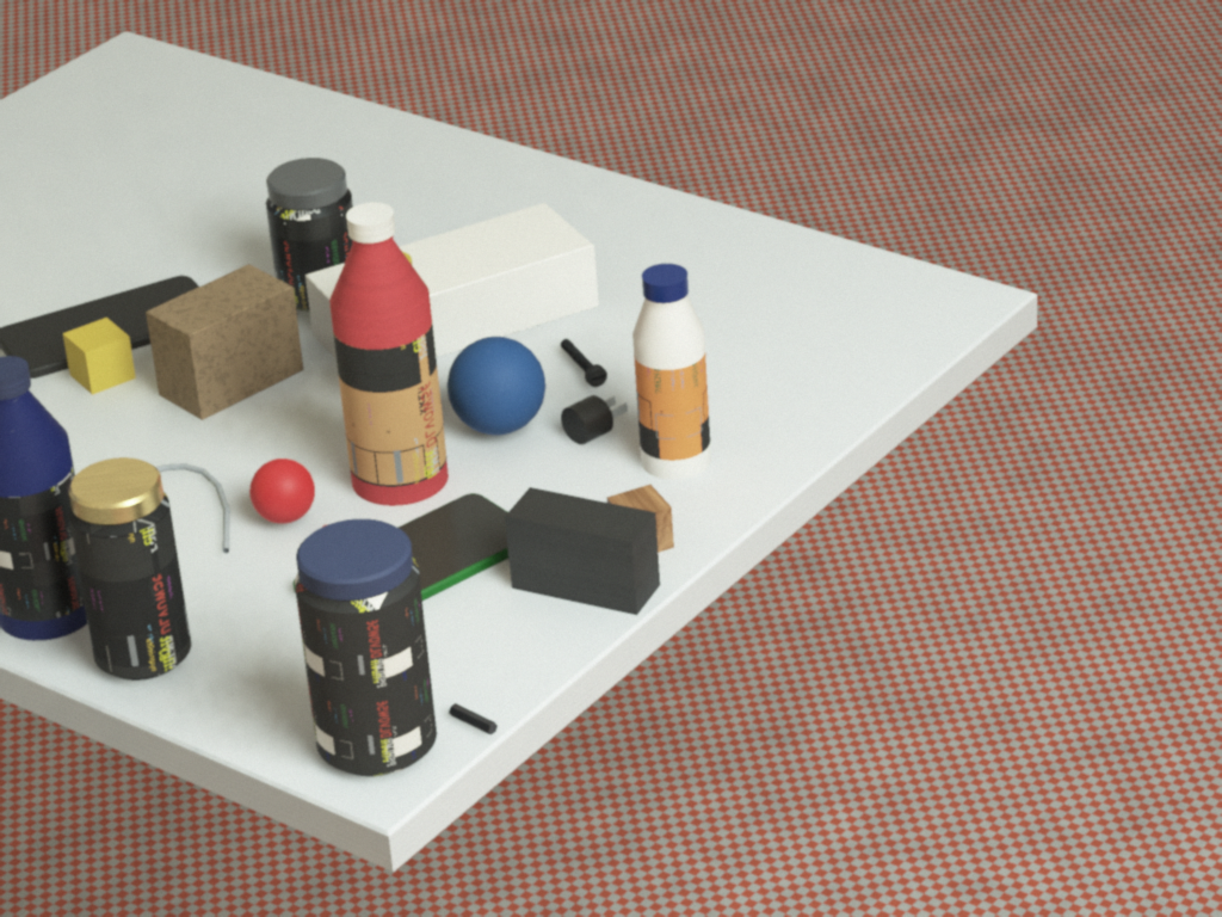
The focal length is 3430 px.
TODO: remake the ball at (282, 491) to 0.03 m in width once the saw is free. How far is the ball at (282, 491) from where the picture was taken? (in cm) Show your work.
Physical span ≈ 4.2 cm
Edge pixels: (250, 491), (314, 491)
Span in the image = 314 − 250 = 64 px
Depth = focal length × physical span / span in the image = 3430 × 4.2 / 64 = 225.1 cm
